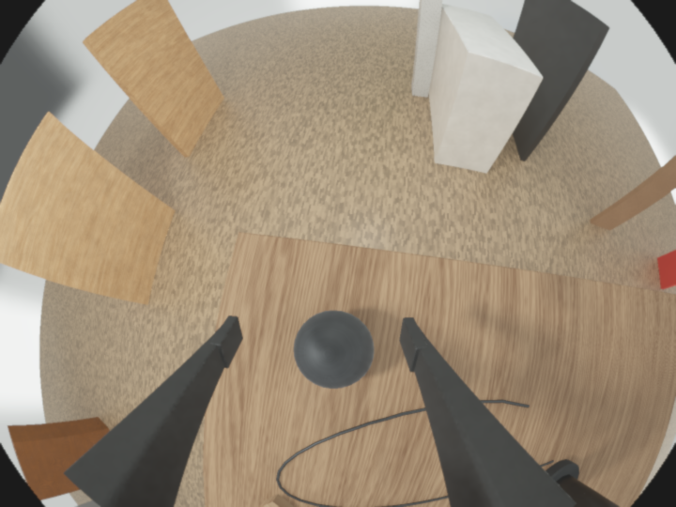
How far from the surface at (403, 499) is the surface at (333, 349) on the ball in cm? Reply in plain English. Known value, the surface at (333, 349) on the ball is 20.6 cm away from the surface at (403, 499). Straight-line distance, the surface at (333, 349) on the ball to the surface at (403, 499): 20.6 cm.
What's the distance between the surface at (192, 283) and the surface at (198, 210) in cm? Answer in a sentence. The surface at (192, 283) and the surface at (198, 210) are 44.9 cm apart.
